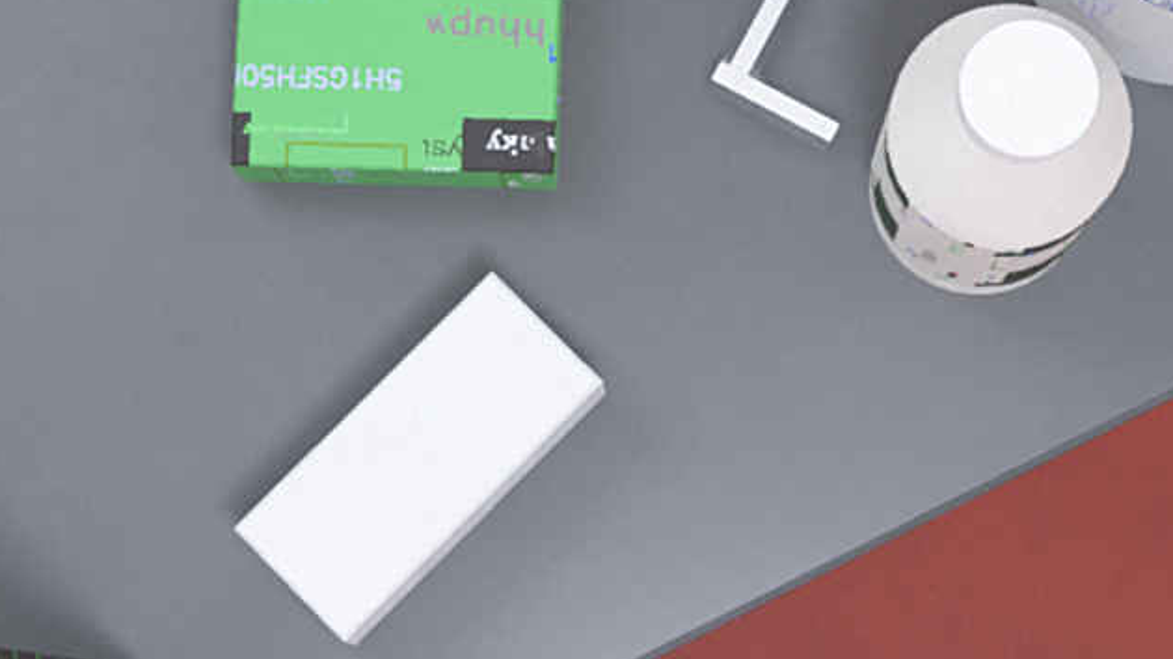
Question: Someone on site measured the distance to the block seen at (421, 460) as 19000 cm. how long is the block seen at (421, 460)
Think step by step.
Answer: 19000 cm can't be right, so I'll go by the picture.
Distance from the camera ~ 92.2 cm
Edge pixels: (292, 588), (550, 330)
Size in the image = sqrt((550 - 292)**2 + (588 - 330)**2) = 365 px
Focal length ~ 3720 px
True size = distance from the camera * size in the image / focal length = 92.2 * 365 / 3720 = 9.0 cm
